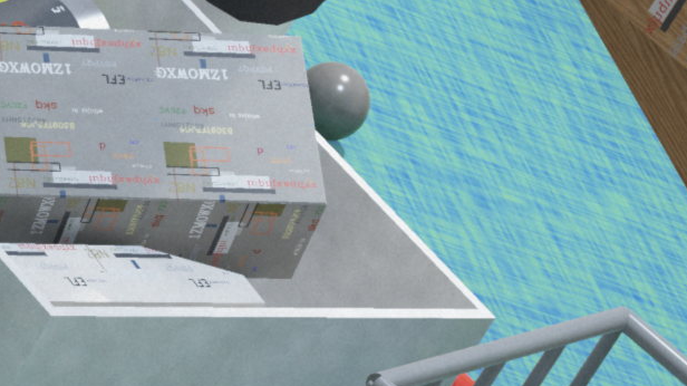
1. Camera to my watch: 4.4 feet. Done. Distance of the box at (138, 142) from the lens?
Approx. 7.2 feet
